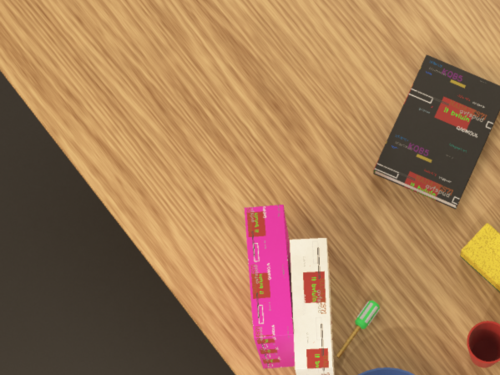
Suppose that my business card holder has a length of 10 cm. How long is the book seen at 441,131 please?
It's 22 cm long.

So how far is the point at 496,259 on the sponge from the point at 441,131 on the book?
Close to 23 cm.

